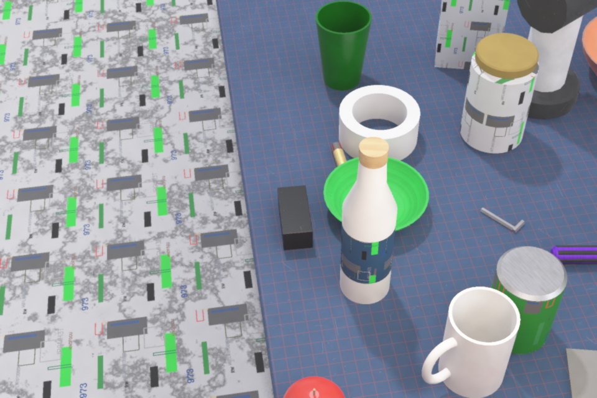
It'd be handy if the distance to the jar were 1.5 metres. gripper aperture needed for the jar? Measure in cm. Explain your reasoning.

Depth ≈ 114.1 cm
Edges: (467, 85), (530, 100)
Span in pixels = sqrt((530 - 467)^2 + (100 - 85)^2) = 65 px
Focal length ≈ 870 px
Actual span = depth * span in pixels / focal length = 114.1 * 65 / 870 = 8.5 cm
